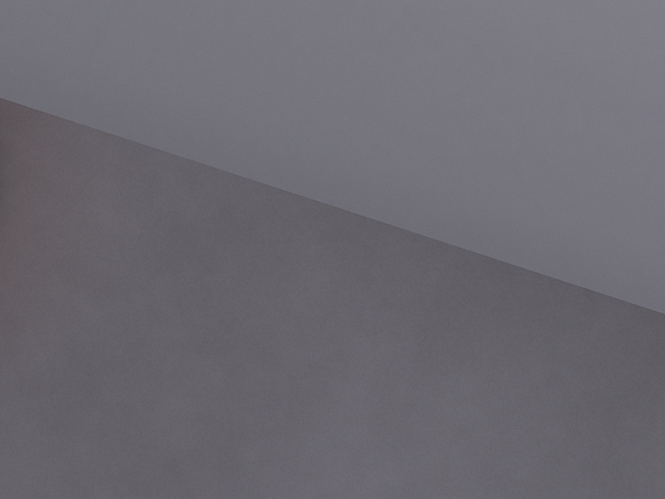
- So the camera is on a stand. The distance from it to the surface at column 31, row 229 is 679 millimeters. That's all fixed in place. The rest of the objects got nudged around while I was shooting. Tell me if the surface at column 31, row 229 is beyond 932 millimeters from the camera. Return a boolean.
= false
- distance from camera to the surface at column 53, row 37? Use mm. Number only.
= 247
